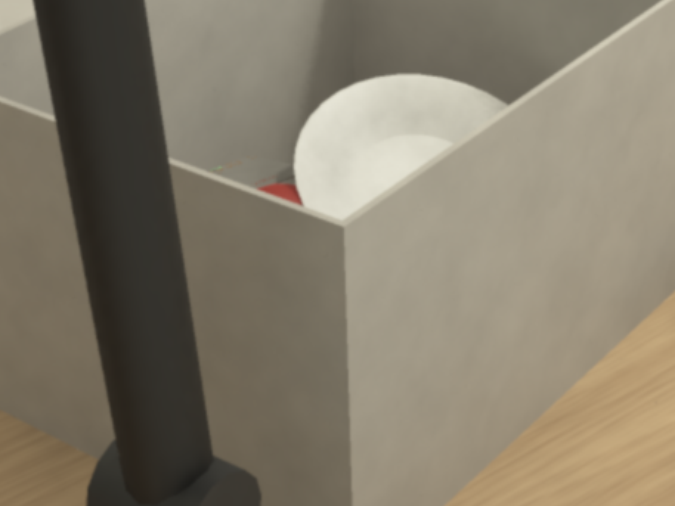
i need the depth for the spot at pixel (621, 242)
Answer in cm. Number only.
107
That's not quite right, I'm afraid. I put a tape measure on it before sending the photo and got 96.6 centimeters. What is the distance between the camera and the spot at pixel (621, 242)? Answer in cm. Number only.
96.6
